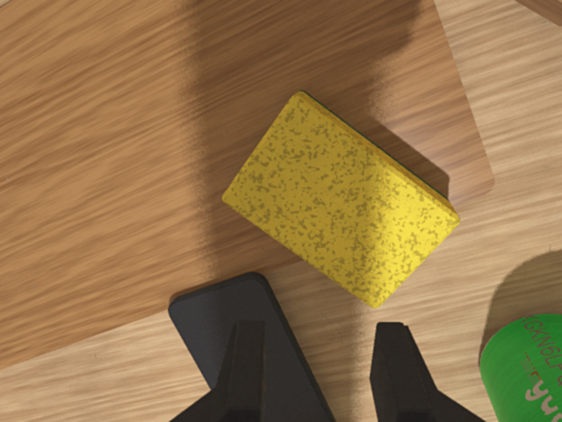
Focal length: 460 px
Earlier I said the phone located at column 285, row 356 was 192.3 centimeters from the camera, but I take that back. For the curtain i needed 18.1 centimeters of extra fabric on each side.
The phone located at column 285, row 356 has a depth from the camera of 30.5 centimeters.
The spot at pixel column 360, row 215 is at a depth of 23.9 centimeters.
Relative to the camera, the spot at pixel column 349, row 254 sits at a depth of 24.7 centimeters.
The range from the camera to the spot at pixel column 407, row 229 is 23.8 centimeters.
